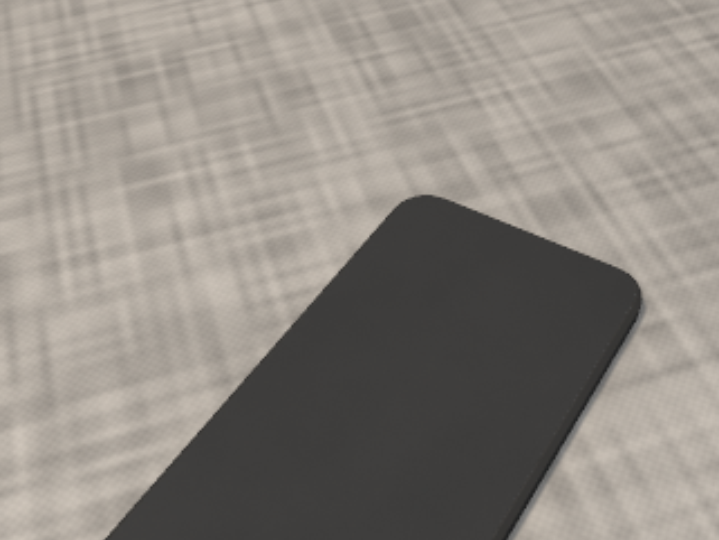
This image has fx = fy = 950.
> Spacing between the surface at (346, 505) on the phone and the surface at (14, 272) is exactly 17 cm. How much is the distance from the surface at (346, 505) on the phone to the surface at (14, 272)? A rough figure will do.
17 cm
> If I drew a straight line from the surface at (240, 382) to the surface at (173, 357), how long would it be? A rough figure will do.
3 cm
